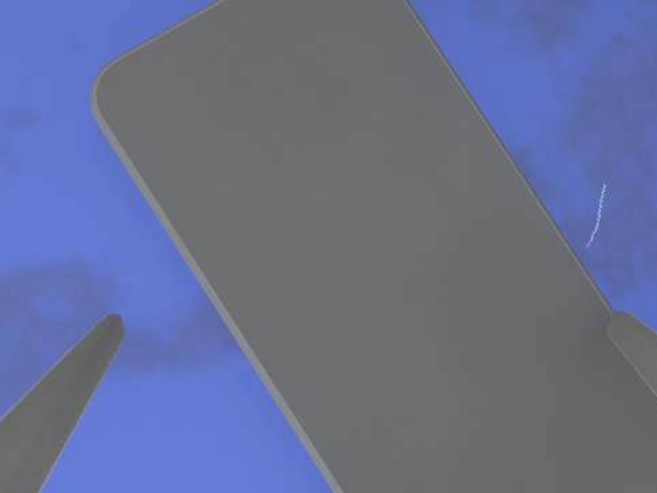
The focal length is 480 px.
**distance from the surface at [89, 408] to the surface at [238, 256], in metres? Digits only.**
0.048

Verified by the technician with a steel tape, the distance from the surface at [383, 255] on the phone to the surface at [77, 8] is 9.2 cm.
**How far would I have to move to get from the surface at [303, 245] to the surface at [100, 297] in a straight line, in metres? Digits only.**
0.048

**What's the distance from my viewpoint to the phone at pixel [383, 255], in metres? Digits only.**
0.105

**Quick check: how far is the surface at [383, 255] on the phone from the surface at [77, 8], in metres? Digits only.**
0.092

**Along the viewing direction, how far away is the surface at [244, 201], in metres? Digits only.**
0.104

